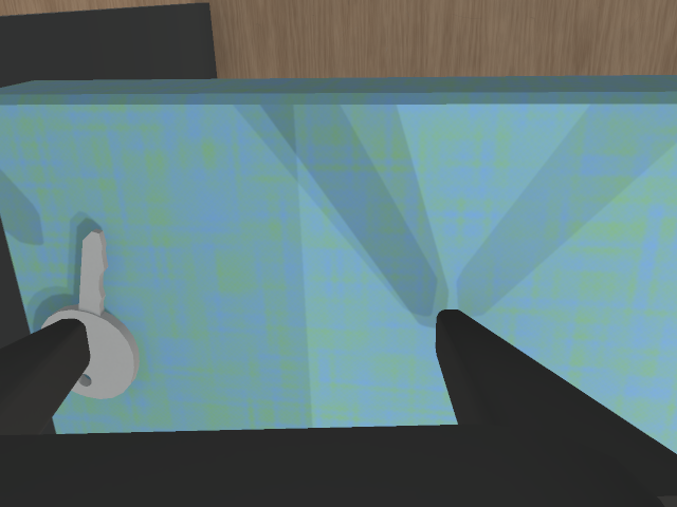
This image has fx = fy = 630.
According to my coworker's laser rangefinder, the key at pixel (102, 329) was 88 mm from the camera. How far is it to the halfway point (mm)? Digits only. 44
